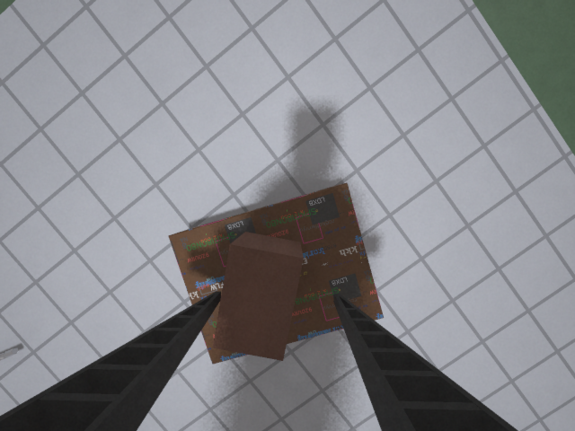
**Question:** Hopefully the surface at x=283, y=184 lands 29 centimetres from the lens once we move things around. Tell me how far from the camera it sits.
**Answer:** 21.3 centimetres

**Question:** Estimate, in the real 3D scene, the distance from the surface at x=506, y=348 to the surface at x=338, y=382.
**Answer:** 16.9 centimetres

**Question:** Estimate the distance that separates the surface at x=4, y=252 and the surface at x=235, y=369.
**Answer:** 25.5 centimetres

